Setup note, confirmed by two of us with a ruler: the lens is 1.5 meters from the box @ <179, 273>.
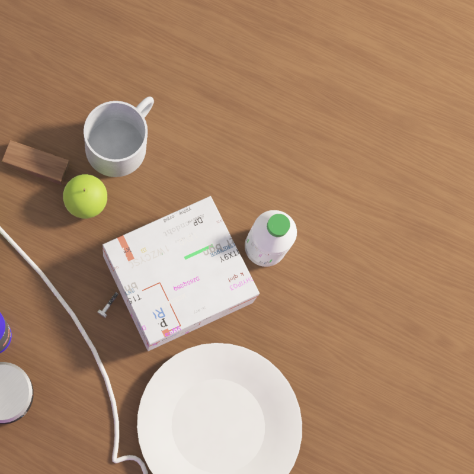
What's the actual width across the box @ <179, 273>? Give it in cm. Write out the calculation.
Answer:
Distance from the camera = 150.0 cm, as given
Endpoints: (123, 298), (235, 246)
Size in the image = √((235 − 123)² + (298 − 246)²) = 123 px
Focal length ≈ 1050 px
True size = distance from the camera × size in the image / focal length = 150.0 × 123 / 1050 = 17.6 cm
